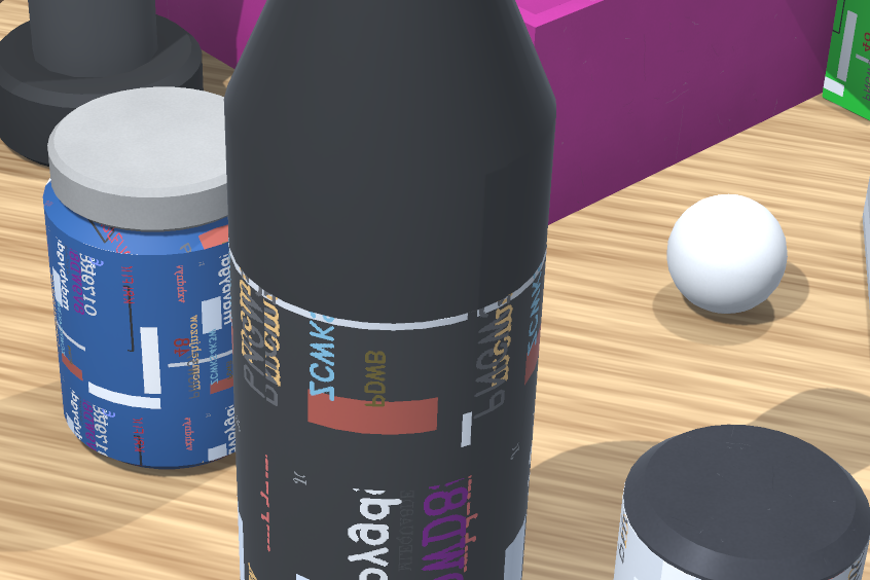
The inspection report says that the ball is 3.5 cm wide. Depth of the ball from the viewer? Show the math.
Physical size = 3.5 cm, as given
Opposite edges: (673, 227), (780, 280)
Size in pixels = √((780 - 673)² + (280 - 227)²) = 119 px
Focal length ≈ 1960 px
Depth = focal length · physical size / size in pixels = 1960 · 3.5 / 119 = 57.6 cm
